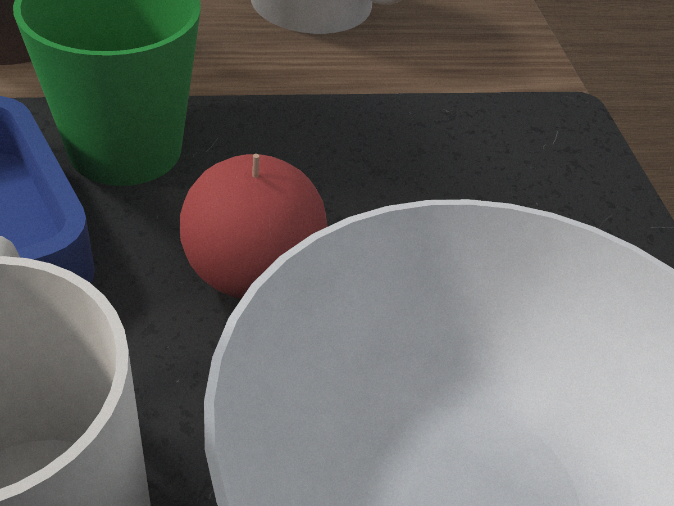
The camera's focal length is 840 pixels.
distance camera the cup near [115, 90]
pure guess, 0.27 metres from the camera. approximately 0.354 metres
